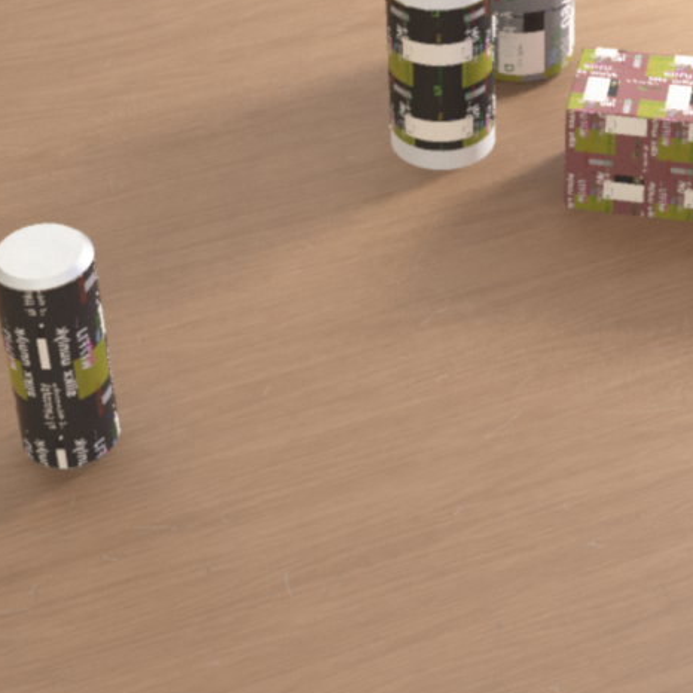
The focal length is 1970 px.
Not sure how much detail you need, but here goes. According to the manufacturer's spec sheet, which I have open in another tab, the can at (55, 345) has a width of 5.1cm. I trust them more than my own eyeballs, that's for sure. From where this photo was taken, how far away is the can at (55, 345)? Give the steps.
True size ~ 5.1 cm (from the question)
Endpoints: (6, 355), (106, 337)
Size in the image = sqrt((106 - 6)**2 + (355 - 337)**2) = 102 px
Depth = focal length * true size / size in the image = 1970 * 5.1 / 102 = 98.5 cm
